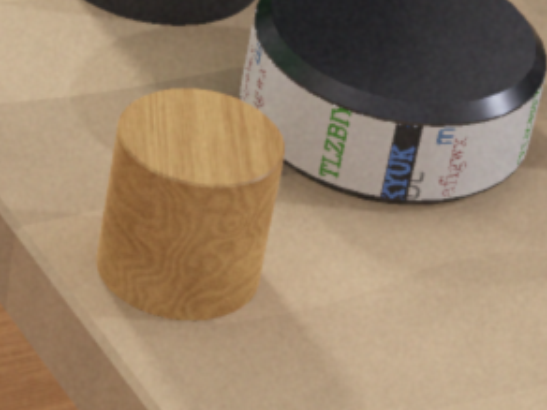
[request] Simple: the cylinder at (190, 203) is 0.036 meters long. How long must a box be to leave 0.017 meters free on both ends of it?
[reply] That comes to 0.07 meters.
